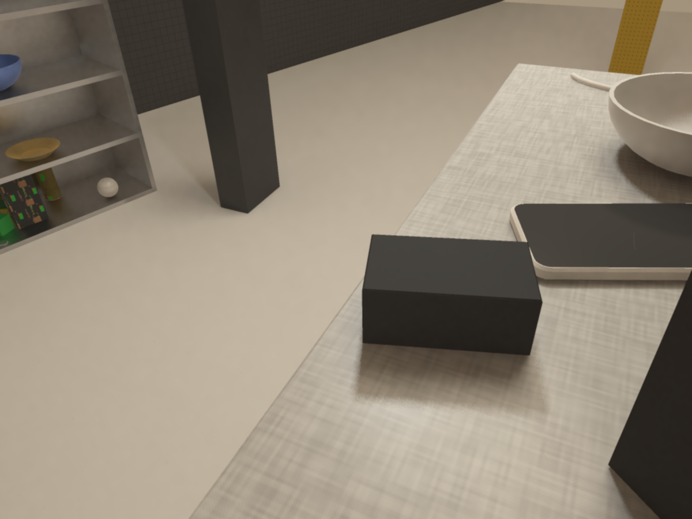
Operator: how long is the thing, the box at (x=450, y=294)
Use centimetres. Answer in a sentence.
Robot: The overall length of the box at (x=450, y=294) works out to 7.5 centimeters.
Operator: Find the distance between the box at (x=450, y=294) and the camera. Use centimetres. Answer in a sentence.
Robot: The distance between the lens and the box at (x=450, y=294) is 23 centimeters.
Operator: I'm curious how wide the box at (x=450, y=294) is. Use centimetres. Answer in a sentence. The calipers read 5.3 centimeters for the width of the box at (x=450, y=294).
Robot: The box at (x=450, y=294) measures 5.3 centimeters across.
